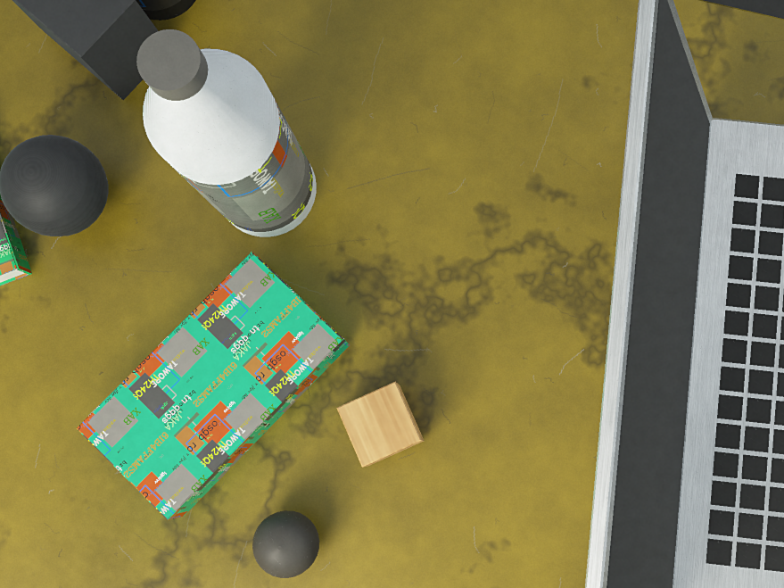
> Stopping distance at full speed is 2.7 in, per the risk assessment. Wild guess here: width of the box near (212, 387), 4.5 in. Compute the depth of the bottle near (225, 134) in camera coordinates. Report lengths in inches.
18.6 in
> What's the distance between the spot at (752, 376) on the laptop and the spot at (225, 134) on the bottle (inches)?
14.5 in
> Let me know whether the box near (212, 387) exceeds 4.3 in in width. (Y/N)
N
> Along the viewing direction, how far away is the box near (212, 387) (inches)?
23.3 in
